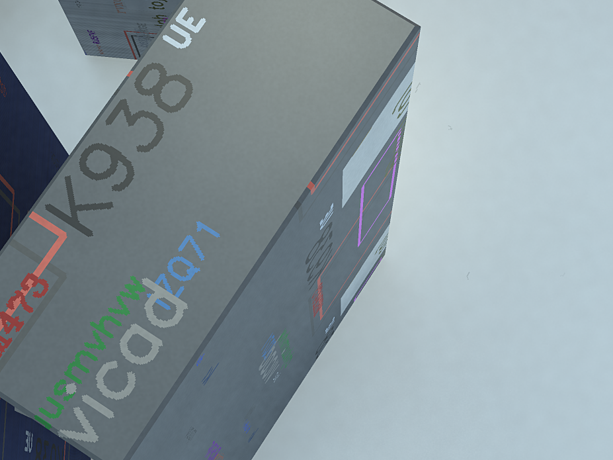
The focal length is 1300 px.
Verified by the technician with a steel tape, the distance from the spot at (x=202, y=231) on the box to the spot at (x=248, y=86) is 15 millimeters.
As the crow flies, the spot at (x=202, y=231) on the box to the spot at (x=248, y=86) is 15 millimeters.
